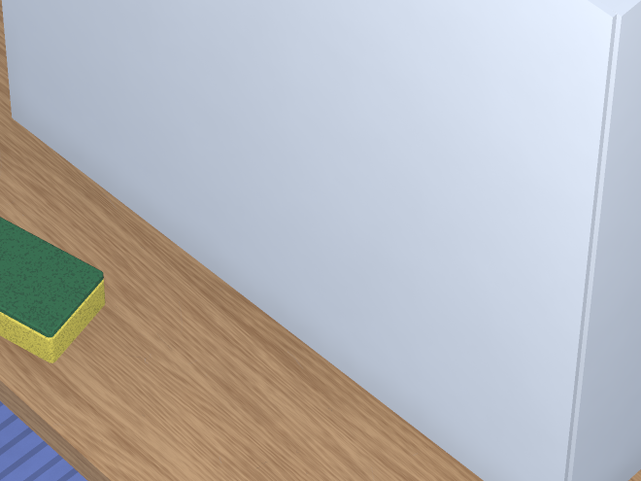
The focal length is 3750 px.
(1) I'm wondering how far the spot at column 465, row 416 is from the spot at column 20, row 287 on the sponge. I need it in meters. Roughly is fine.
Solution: 0.3 metres.
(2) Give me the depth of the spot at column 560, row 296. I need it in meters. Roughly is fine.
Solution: 2.2 metres.
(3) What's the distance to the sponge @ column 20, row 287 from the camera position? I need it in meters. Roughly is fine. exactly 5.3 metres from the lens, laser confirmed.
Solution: 5.3 metres.
